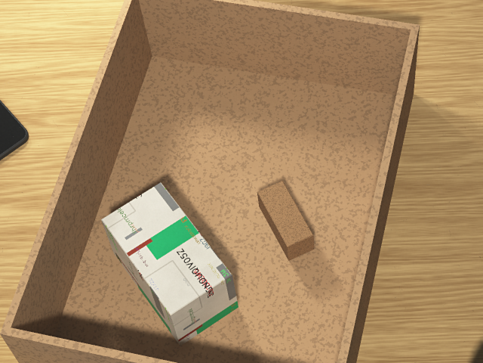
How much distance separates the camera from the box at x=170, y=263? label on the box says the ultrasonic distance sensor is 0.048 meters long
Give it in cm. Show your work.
Physical size ≈ 14.1 cm
Edge pixels: (129, 203), (214, 322)
Apparent size = sqrt((214 - 129)^2 + (322 - 203)^2) = 146 px
Focal length ≈ 1170 px
Distance from the camera = focal length * physical size / apparent size = 1170 * 14.1 / 146 = 113.0 cm
